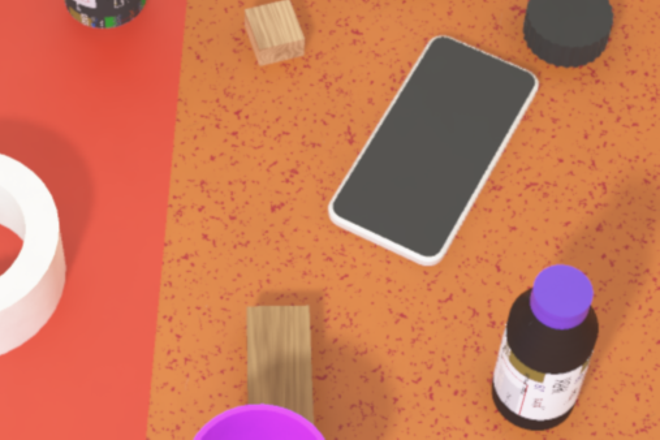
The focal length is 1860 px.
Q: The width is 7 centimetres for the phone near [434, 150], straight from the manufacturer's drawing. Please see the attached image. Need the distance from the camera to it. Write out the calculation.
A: Real span = 7.0 cm (given)
Edges: (381, 119), (487, 178)
Apparent span = √((487 − 381)² + (178 − 119)²) = 121 px
Distance from the camera = focal length × real span ÷ apparent span = 1860 × 7.0 ÷ 121 = 107.6 cm
